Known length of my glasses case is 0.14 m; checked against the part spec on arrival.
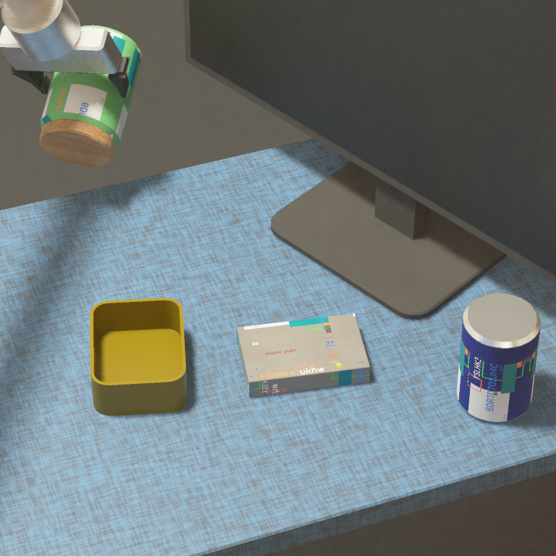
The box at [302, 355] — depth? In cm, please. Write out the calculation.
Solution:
Actual span: about 12.3 cm
Edges: (241, 362), (364, 346)
Span in the image = sqrt((364 - 241)^2 + (362 - 346)^2) = 124 px
Focal length: about 2030 px
Distance from the camera = focal length * actual span / span in the image = 2030 * 12.3 / 124 = 201.4 cm
